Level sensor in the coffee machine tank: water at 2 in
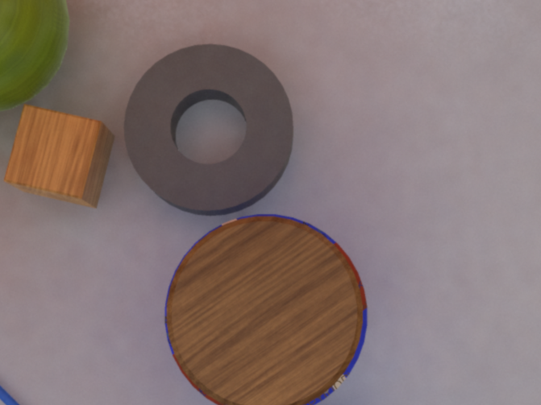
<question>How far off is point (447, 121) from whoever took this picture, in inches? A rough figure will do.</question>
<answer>17</answer>
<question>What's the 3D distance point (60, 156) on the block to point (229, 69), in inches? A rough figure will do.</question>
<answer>3</answer>
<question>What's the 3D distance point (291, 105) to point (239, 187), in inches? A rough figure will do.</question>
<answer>2</answer>
